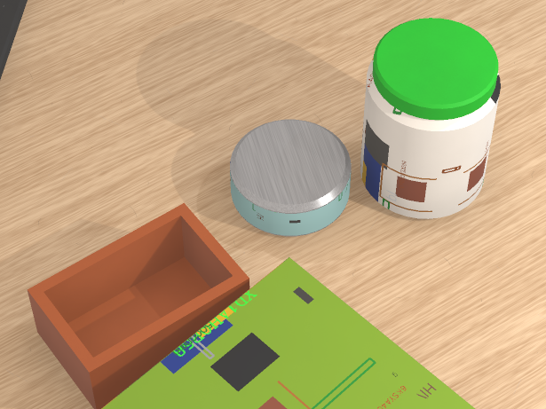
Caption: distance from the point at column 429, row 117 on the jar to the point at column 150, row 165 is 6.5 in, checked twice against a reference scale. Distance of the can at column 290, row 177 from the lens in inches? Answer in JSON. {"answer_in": 28.6}
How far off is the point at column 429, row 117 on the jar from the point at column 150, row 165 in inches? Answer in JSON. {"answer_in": 6.5}
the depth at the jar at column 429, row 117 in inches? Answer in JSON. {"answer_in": 26.7}
